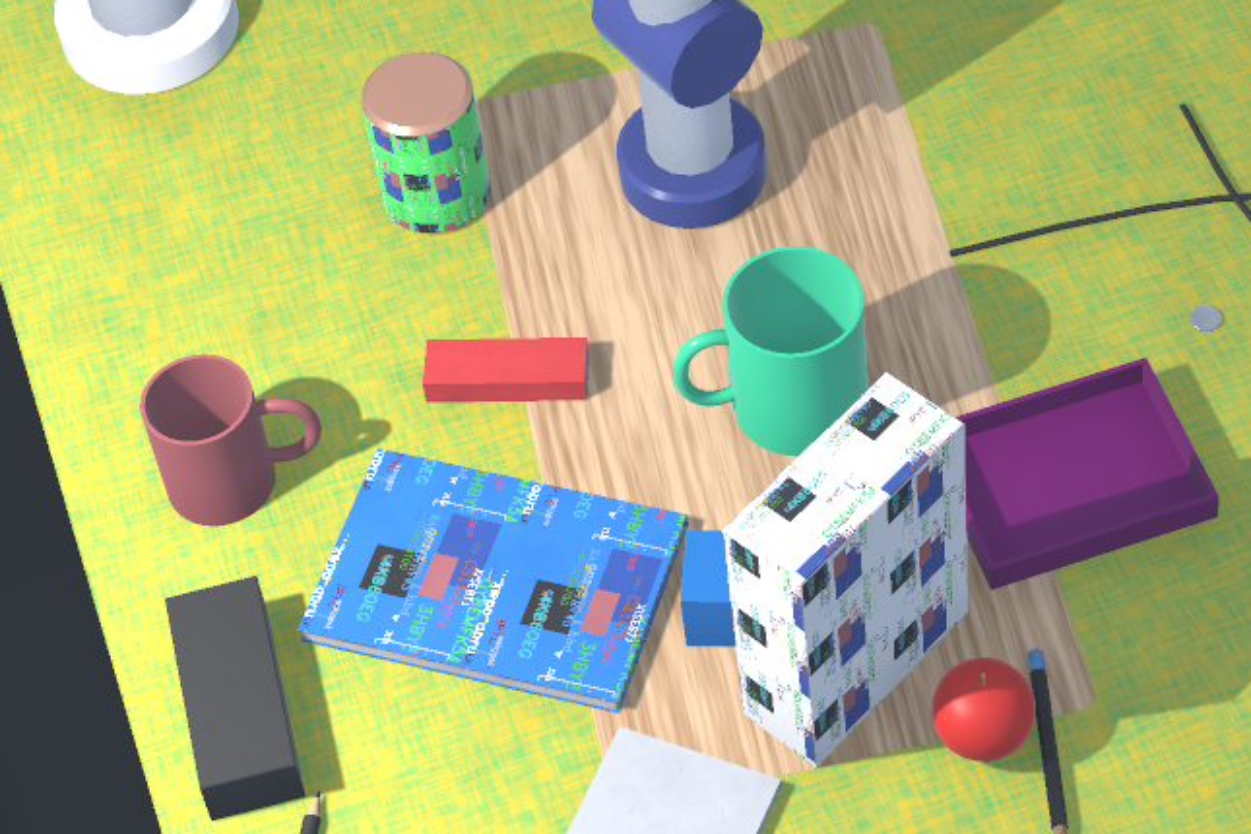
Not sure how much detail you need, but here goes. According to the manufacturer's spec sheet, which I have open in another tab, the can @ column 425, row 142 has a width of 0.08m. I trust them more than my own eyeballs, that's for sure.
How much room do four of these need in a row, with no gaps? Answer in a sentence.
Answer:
It works out to 0.32m.
